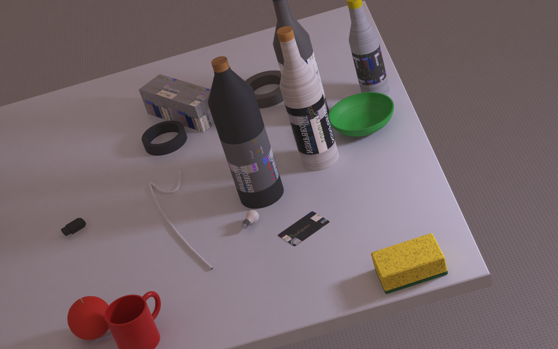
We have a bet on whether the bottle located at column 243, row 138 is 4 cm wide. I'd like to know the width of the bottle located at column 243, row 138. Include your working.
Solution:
Distance from the camera ≈ 219.2 cm
Opposite edges: (219, 139), (264, 124)
Span in pixels = √((264 - 219)² + (139 - 124)²) = 47 px
Focal length ≈ 1180 px
Actual span = distance from the camera × span in pixels / focal length = 219.2 × 47 / 1180 = 8.7 cm
